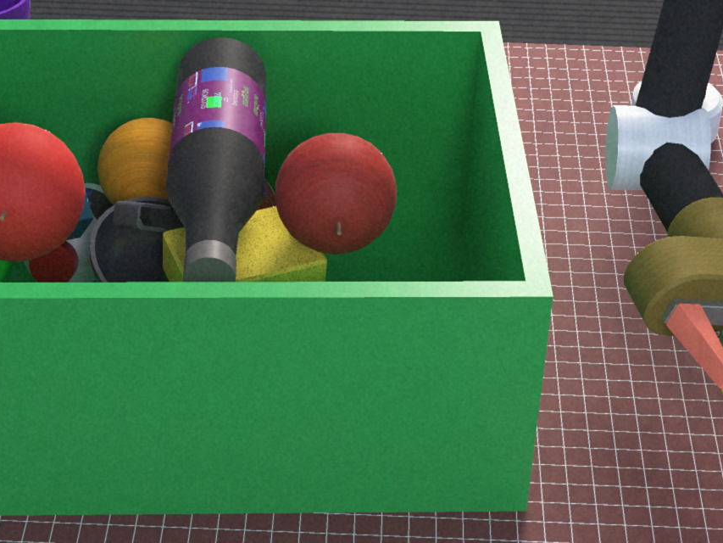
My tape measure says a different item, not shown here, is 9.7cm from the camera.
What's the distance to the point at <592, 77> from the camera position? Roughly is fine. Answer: About 144cm.
